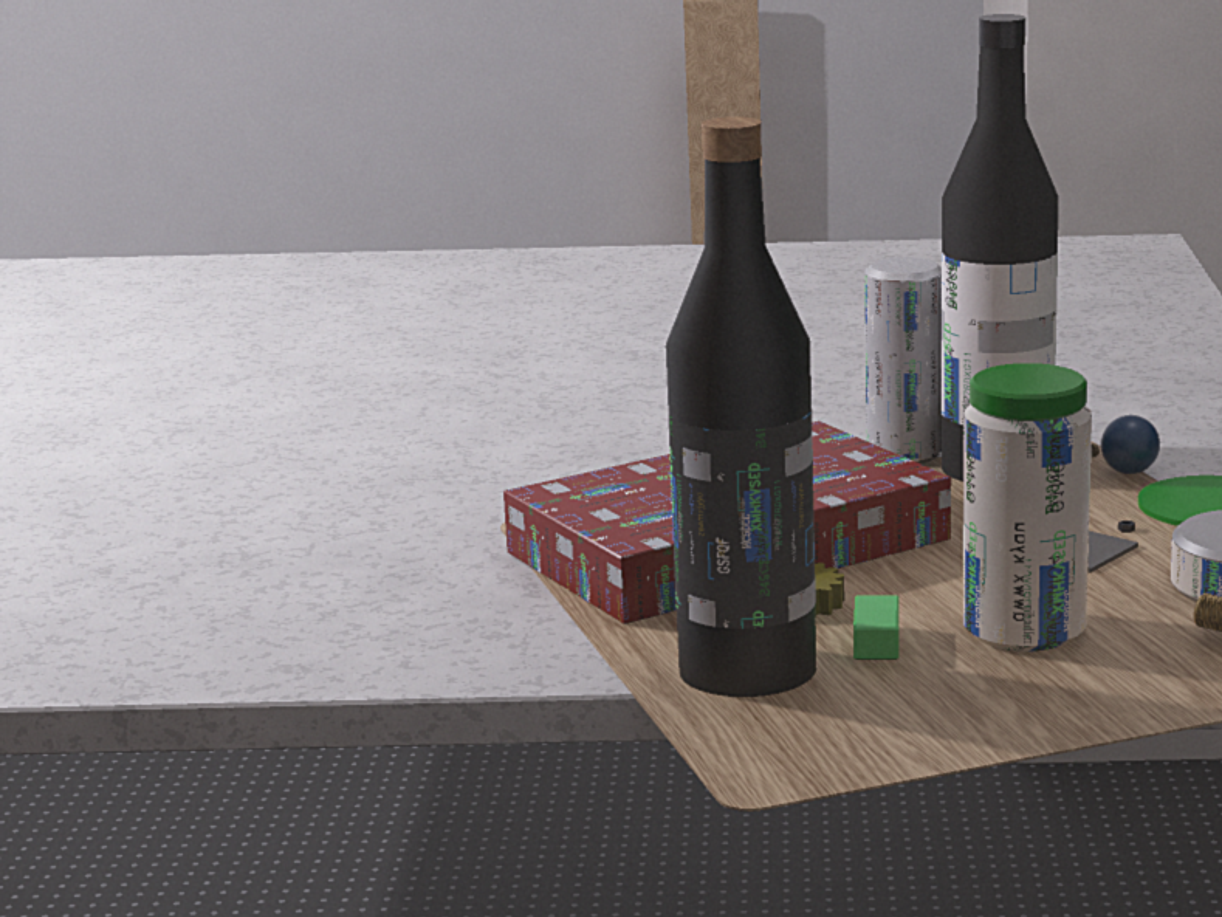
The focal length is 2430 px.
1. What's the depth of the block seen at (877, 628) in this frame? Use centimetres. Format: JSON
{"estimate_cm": 134}
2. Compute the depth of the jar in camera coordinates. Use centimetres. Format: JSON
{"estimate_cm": 132}
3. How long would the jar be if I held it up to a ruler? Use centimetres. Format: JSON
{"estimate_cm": 16}
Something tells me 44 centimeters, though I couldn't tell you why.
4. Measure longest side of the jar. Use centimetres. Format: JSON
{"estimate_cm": 16}
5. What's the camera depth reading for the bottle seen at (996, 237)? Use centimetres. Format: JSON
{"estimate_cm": 155}
